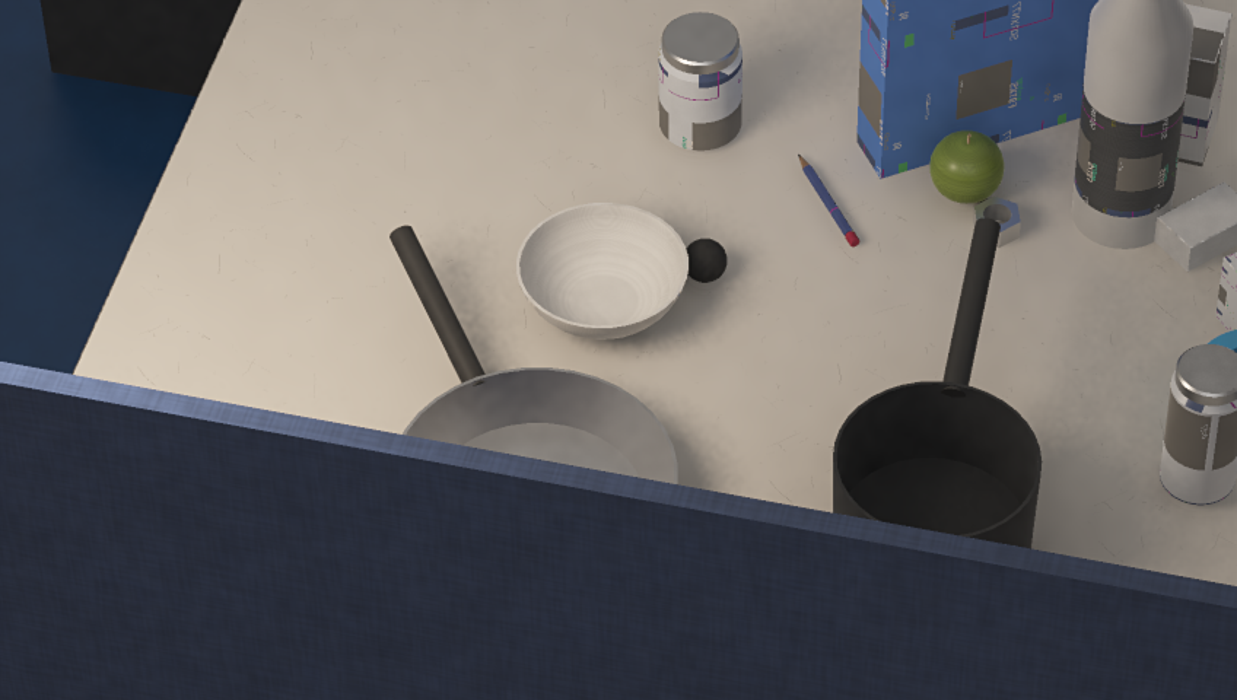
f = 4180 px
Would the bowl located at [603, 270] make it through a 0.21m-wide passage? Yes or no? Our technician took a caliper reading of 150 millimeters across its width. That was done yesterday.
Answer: yes
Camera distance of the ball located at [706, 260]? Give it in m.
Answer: 3.68m
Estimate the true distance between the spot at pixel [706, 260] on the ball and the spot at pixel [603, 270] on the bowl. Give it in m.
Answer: 0.1m
